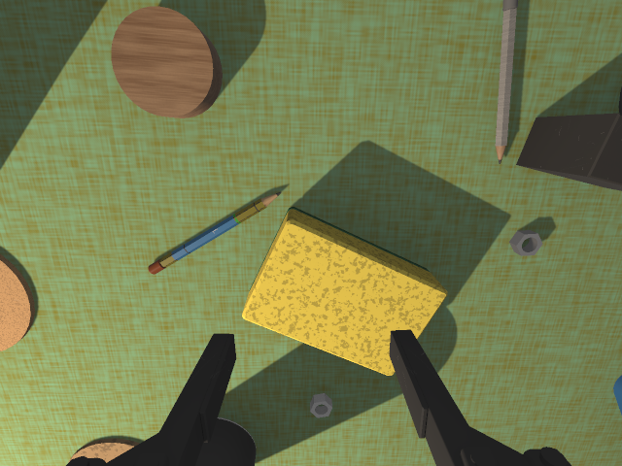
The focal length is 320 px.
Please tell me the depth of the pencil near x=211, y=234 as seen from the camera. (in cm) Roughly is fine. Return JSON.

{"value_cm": 22}

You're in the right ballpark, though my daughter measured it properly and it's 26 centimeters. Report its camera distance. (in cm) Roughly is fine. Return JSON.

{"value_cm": 26}

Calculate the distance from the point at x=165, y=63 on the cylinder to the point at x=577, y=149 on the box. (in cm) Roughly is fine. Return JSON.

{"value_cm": 27}

